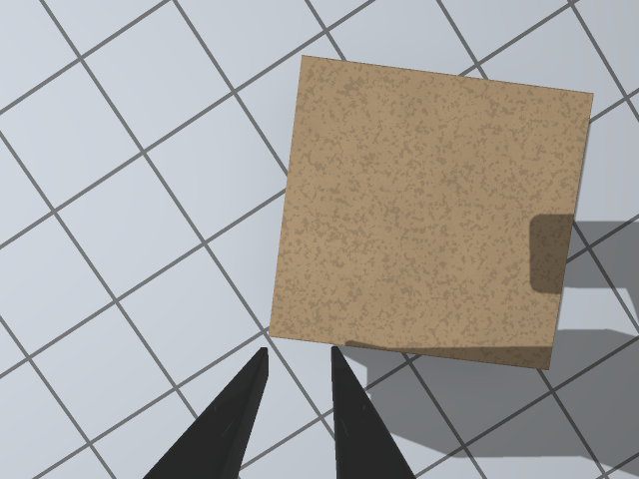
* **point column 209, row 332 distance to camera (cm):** 20.3
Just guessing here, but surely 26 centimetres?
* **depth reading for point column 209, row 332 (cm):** 20.3
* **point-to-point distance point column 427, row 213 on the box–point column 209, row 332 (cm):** 13.1
